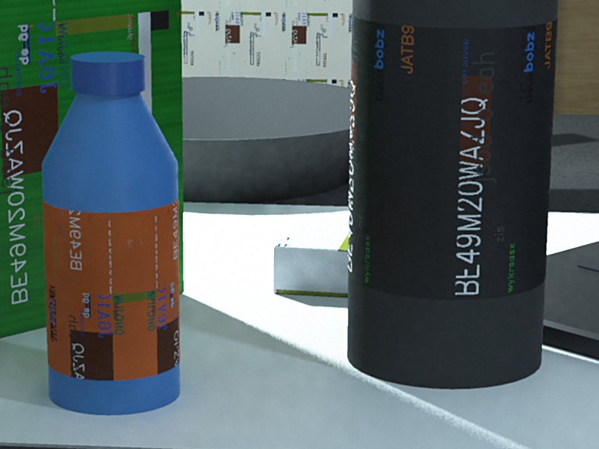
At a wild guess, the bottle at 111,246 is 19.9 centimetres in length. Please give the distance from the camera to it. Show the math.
Physical size ≈ 14.8 cm
Edges: (108, 51), (113, 414)
Apparent size = √((113 − 108)² + (414 − 51)²) = 363 px
Focal length ≈ 1780 px
Depth = focal length × physical size ÷ apparent size = 1780 × 14.8 ÷ 363 = 72.6 cm
